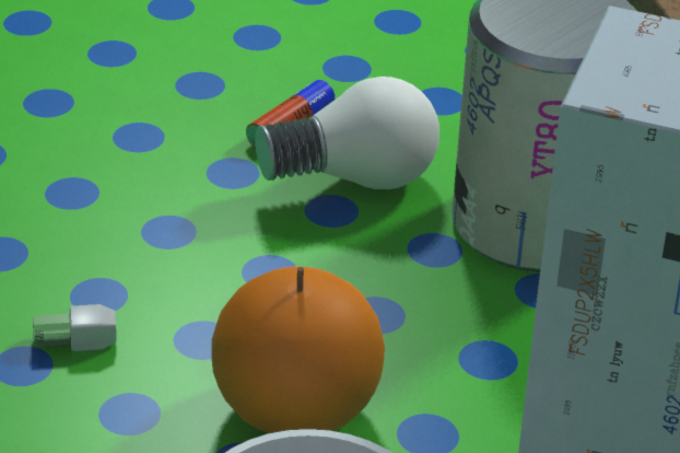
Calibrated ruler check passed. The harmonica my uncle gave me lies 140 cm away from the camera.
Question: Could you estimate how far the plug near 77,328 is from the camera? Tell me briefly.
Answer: 81.4 cm or so.

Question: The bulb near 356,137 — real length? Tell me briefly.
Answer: Approximately 8.1 cm.

